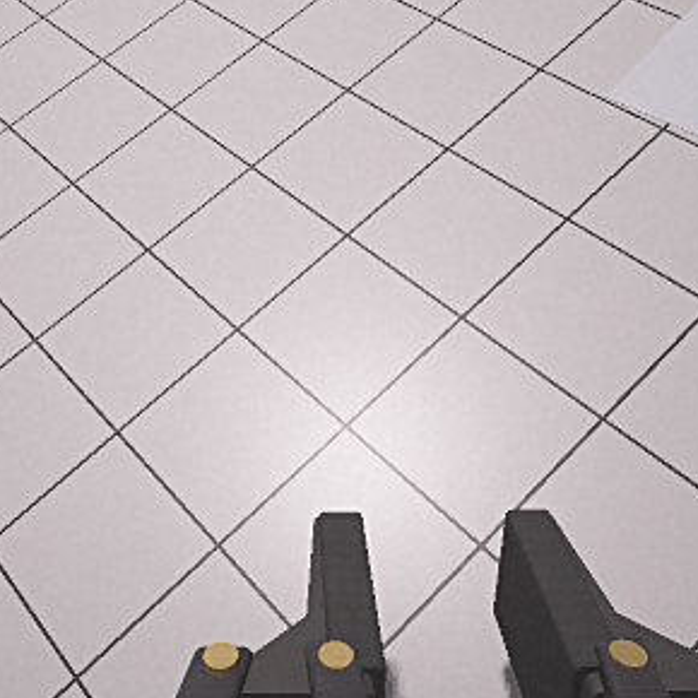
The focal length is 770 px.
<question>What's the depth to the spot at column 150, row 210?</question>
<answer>0.223 meters</answer>
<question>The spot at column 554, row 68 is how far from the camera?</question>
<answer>0.235 meters</answer>
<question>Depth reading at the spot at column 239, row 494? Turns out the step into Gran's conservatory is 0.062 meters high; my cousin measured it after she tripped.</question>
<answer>0.176 meters</answer>
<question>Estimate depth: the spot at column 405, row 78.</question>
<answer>0.24 meters</answer>
